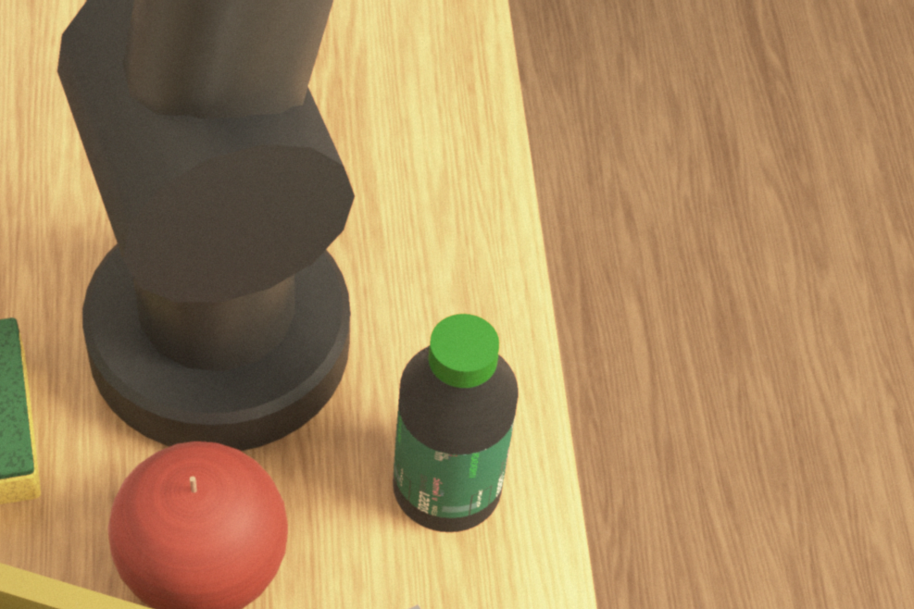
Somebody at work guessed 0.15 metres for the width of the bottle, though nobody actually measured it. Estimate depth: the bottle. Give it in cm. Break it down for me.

Physical size ≈ 5.1 cm
Edges: (397, 417), (512, 428)
Size in pixels = sqrt((512 - 397)^2 + (428 - 417)^2) = 116 px
Focal length ≈ 1800 px
Distance from the camera = focal length * physical size / size in pixels = 1800 * 5.1 / 116 = 79.1 cm
